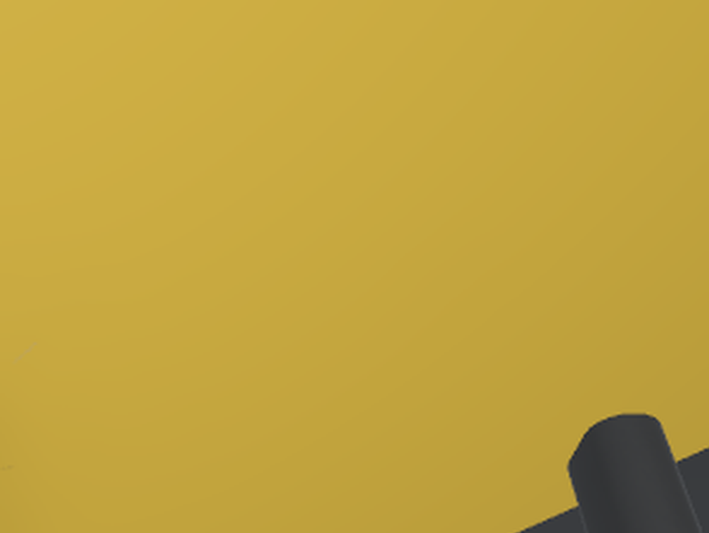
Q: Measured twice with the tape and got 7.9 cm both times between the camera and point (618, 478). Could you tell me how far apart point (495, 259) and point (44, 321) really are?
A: Approx. 5.2 cm
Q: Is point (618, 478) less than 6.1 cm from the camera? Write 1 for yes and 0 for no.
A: 0
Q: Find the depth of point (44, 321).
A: Approx. 8.9 cm
